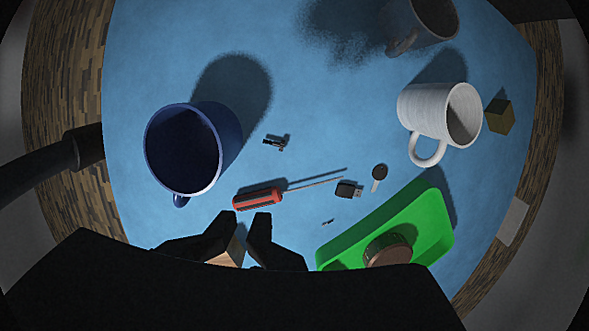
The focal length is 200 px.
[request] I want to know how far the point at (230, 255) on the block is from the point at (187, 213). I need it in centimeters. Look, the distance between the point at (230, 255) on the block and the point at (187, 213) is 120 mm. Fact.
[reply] 12
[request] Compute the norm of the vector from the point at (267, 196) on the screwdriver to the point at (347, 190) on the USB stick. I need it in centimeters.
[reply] 13.1
